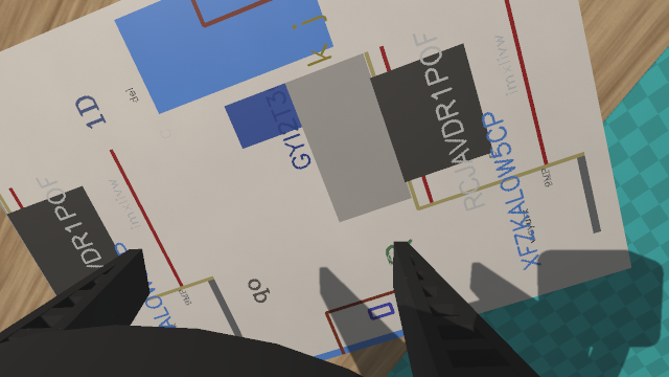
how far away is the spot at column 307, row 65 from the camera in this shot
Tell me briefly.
It's about 8.5in away.

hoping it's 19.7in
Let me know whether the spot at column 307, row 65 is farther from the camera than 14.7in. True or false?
False

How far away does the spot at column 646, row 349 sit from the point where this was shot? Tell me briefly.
The camera is 10.2in from the spot at column 646, row 349.

